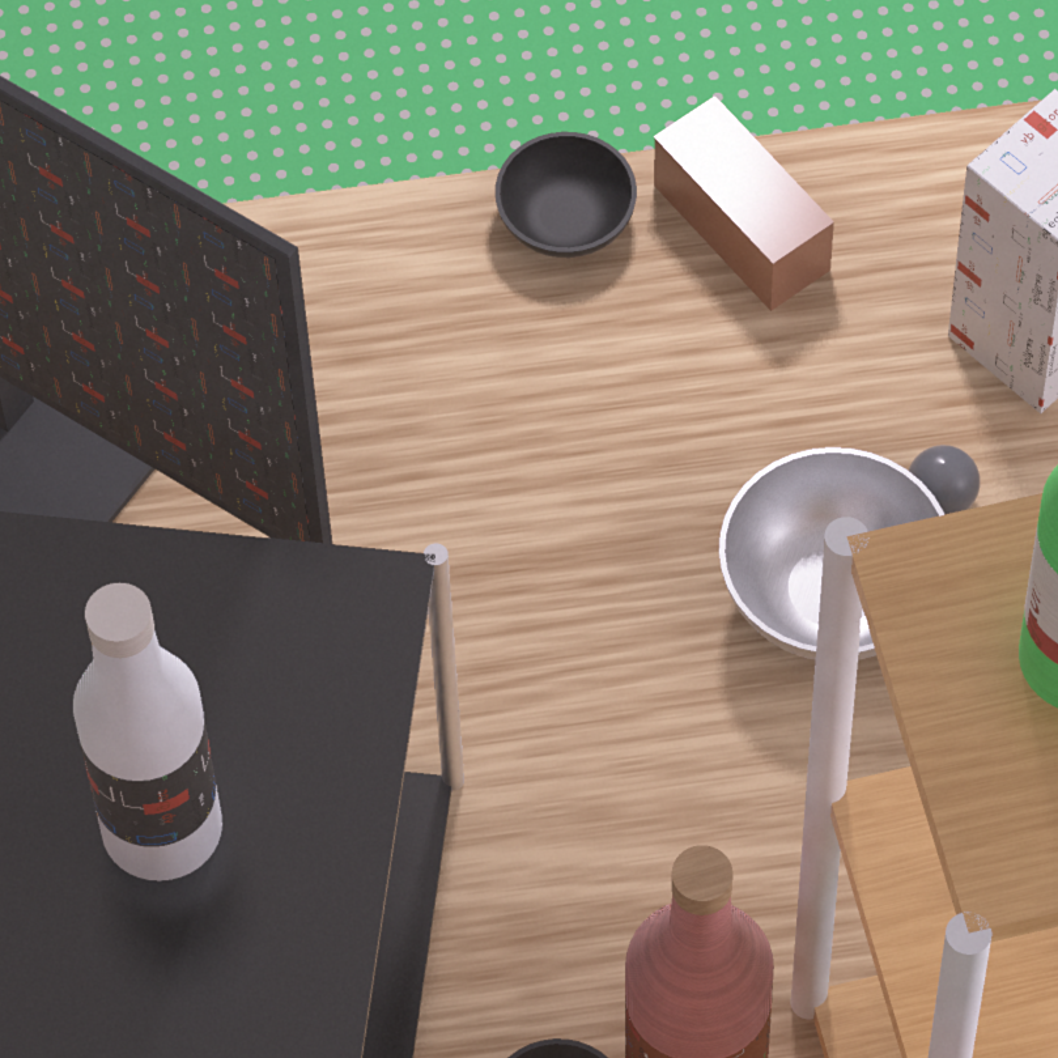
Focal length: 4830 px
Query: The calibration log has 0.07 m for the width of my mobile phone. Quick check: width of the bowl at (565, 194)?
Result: ~0.08 m.
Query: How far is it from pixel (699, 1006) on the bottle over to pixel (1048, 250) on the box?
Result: ~0.51 m.
